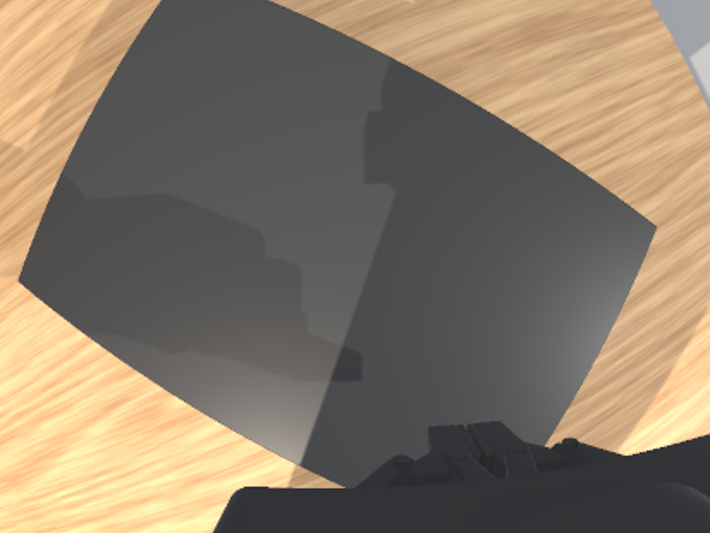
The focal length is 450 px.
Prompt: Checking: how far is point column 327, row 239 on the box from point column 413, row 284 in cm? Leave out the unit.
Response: 3.6

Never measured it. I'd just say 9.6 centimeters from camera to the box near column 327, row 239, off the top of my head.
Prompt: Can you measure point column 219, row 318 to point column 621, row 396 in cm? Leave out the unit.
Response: 21.2

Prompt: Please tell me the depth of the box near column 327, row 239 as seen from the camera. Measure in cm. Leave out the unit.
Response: 16.7

